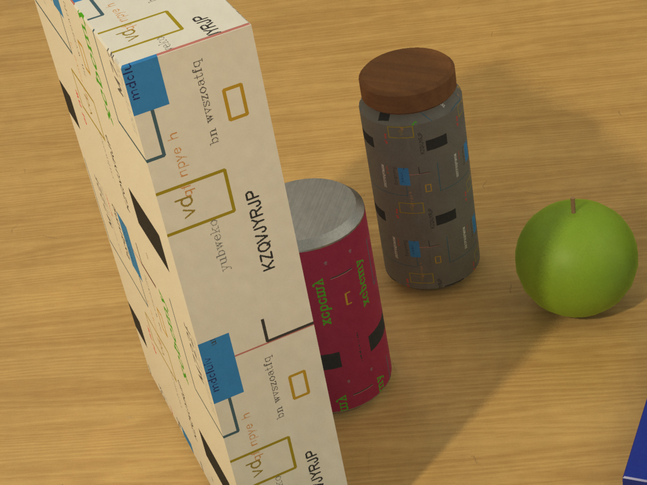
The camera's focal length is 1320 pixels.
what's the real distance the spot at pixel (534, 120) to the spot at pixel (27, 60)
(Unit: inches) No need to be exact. It comes to 19 inches.
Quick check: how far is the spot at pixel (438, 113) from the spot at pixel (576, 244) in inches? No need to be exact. ~4 inches
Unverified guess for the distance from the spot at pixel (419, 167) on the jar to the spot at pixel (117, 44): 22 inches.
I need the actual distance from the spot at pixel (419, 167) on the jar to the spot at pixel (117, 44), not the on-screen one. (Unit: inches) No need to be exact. About 12 inches, straight-line.
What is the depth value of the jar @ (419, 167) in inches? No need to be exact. Somewhere near 30 inches.
